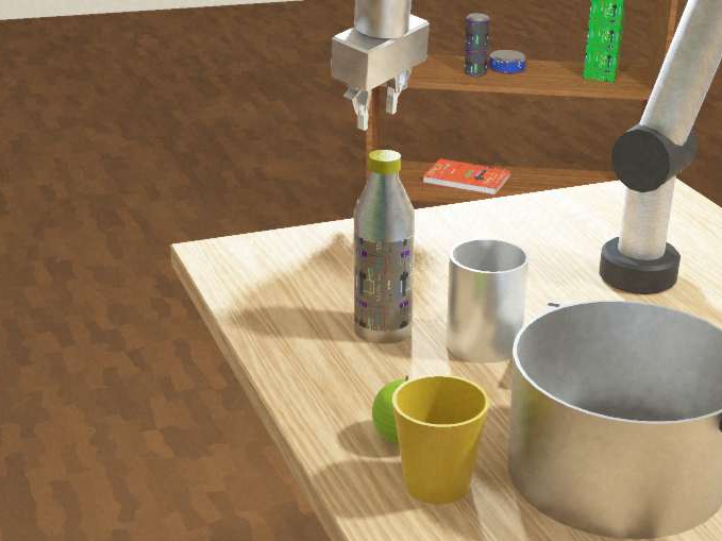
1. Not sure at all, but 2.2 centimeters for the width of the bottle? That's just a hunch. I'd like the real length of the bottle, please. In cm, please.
19.5 centimeters
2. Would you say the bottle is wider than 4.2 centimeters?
Yes
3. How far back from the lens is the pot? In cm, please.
92 centimeters
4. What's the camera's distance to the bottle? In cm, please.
115.4 centimeters
